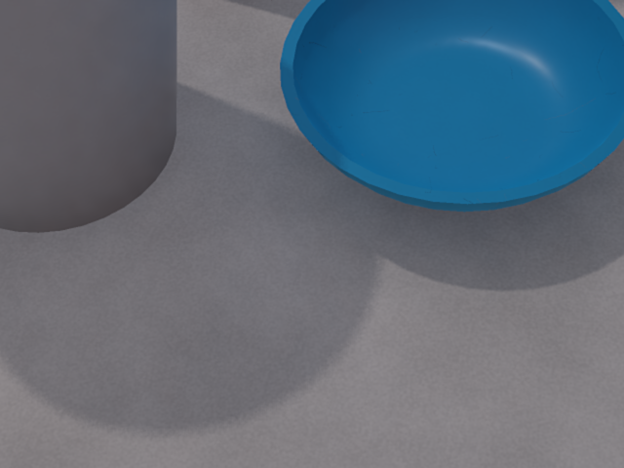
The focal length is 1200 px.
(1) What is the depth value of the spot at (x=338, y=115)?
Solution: 11 inches.
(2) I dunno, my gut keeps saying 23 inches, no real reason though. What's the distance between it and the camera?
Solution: 11 inches.
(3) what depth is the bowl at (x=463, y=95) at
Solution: 11 inches.
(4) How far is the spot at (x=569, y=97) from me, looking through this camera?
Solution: 11 inches.
